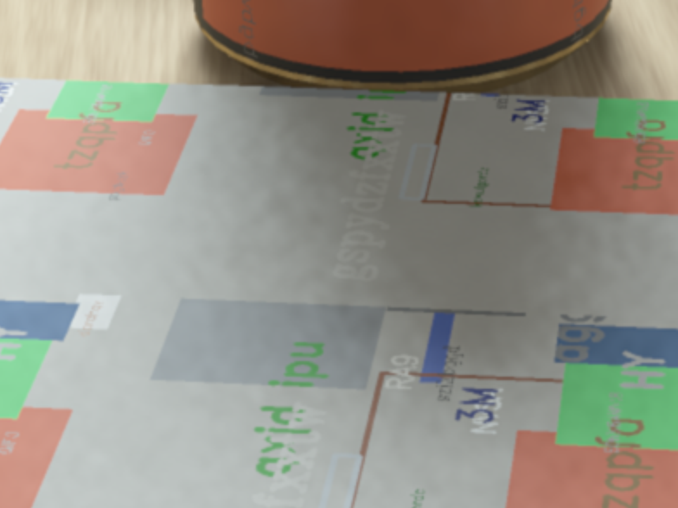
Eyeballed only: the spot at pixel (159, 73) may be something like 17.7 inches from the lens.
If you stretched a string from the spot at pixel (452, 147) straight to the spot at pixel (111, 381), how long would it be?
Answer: 2.6 inches
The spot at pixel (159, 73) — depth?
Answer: 15.9 inches
